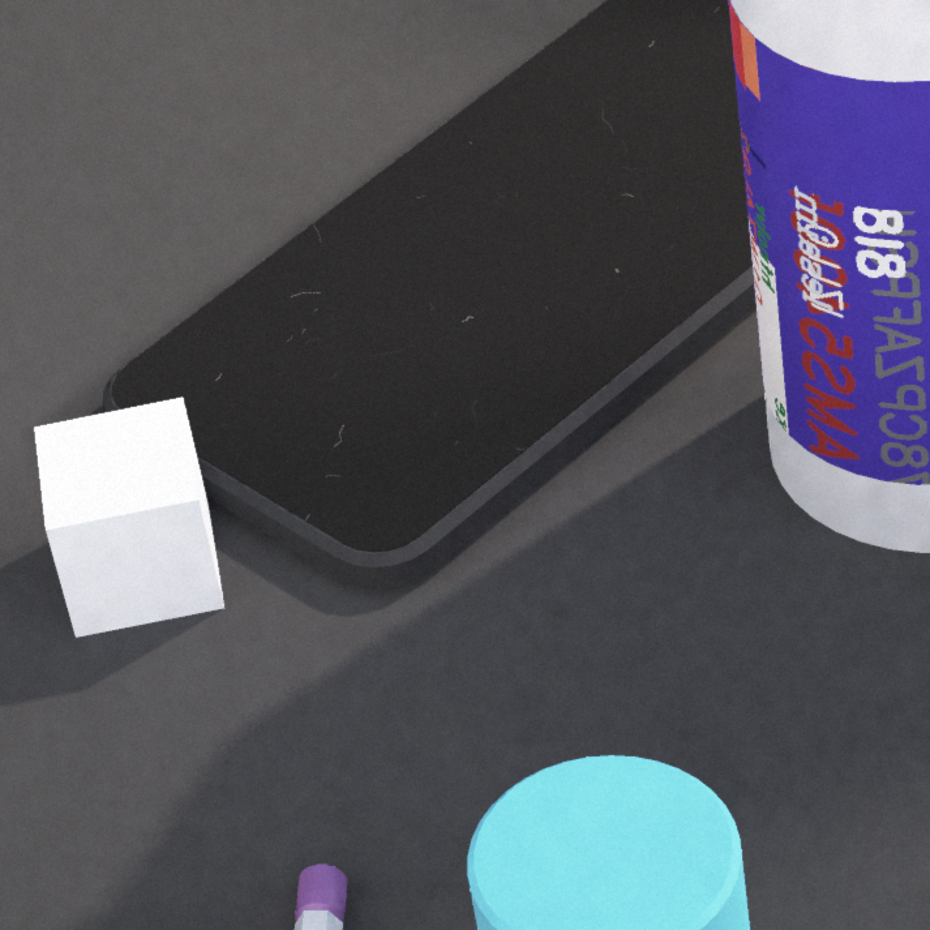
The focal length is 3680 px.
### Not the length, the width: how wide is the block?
0.026 m

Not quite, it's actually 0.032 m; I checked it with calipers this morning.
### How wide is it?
0.032 m

